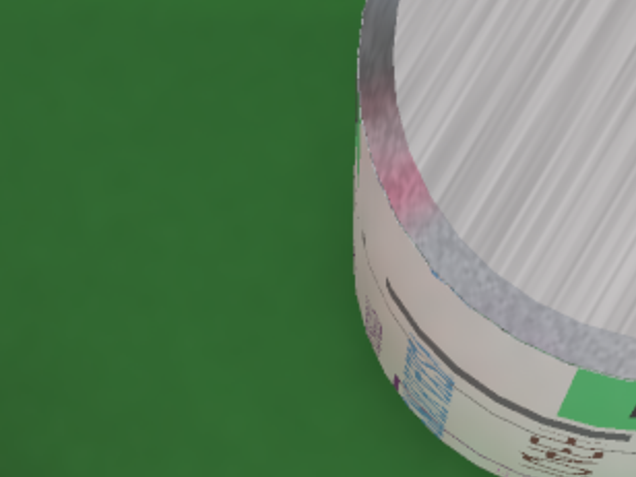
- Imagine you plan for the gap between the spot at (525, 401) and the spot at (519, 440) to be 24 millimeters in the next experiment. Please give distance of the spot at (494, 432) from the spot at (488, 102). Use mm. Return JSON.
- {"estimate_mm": 76}
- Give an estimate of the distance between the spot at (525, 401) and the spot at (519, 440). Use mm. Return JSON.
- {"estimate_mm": 30}
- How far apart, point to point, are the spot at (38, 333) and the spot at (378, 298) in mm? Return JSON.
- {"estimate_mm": 68}
